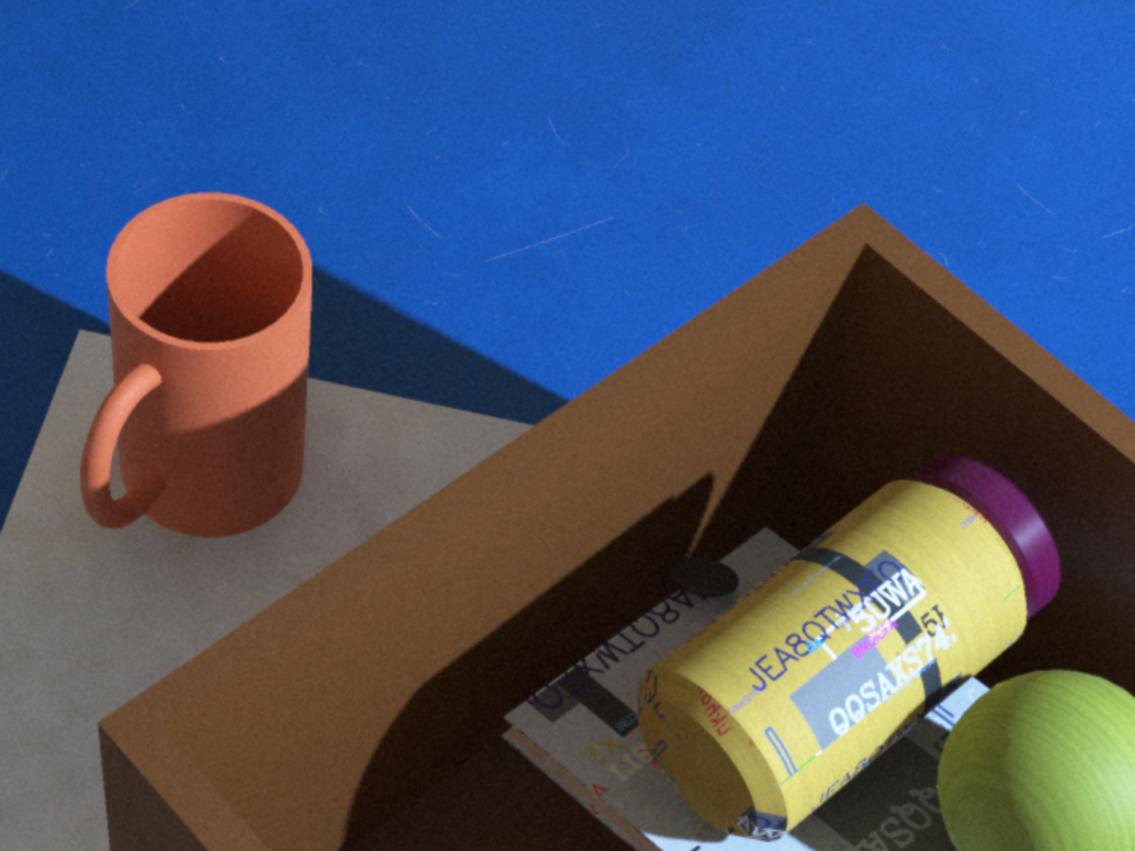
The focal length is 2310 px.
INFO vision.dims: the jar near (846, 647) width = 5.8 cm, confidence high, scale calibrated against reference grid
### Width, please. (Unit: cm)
5.8

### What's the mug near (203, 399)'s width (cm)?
6.6

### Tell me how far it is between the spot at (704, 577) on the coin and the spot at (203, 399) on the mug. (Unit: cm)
17.6

